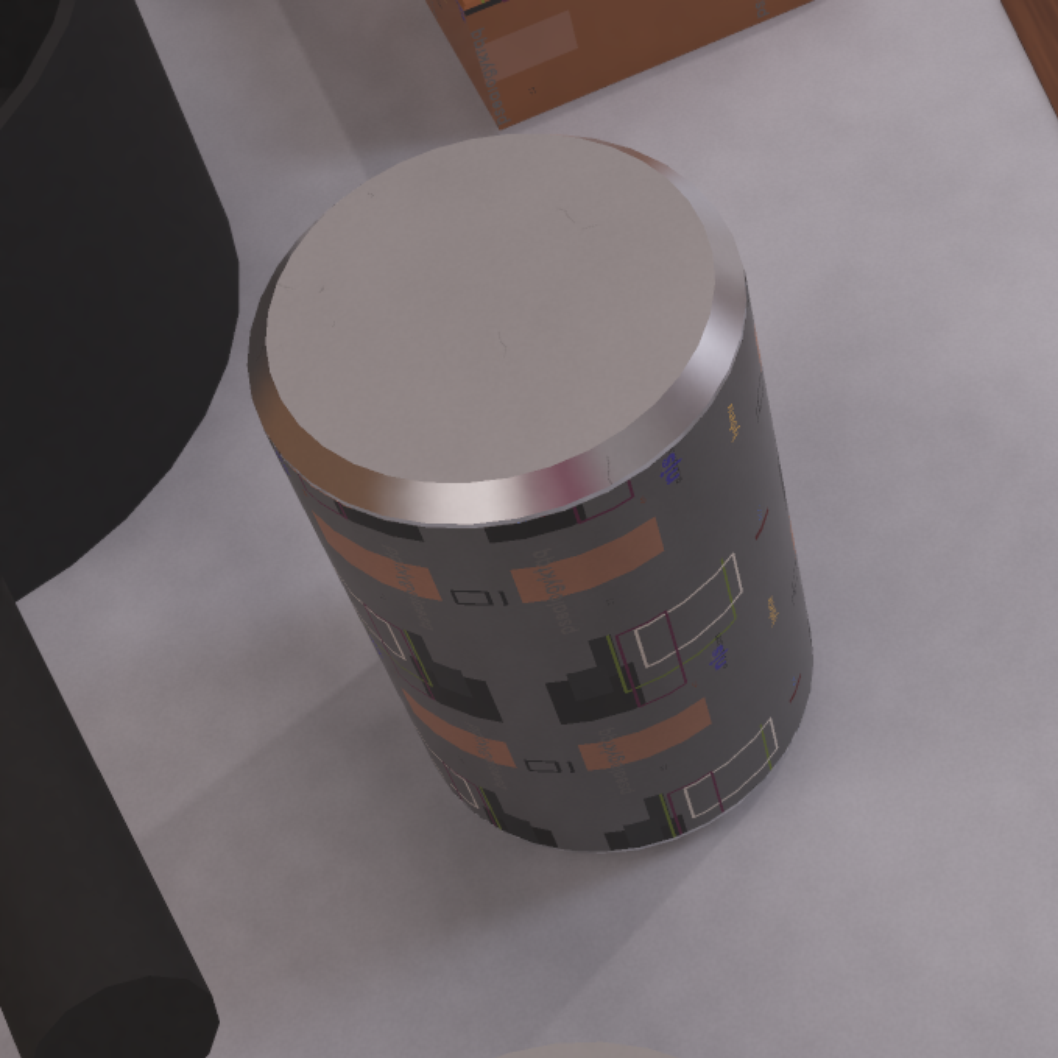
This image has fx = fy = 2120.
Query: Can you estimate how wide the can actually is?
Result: About 7.2 centimetres
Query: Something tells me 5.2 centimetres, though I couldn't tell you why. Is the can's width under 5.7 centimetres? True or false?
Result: False
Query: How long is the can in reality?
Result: About 12.5 centimetres
